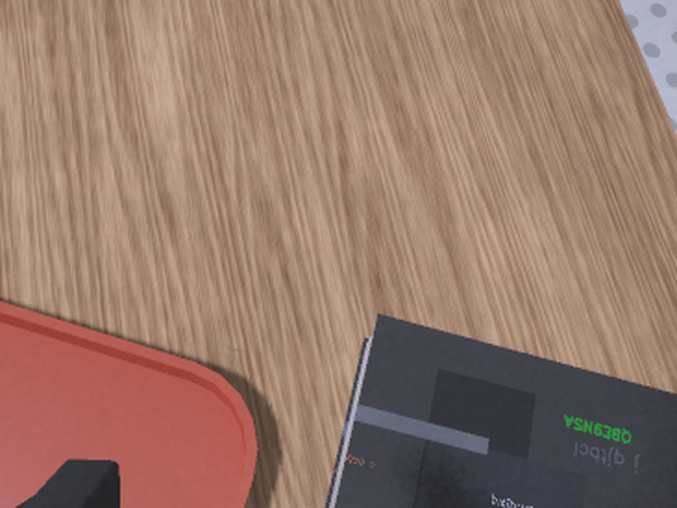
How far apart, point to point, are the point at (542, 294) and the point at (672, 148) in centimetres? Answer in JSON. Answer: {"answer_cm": 10.6}
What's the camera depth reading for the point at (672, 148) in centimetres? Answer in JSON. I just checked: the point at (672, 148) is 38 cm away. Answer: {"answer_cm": 38}
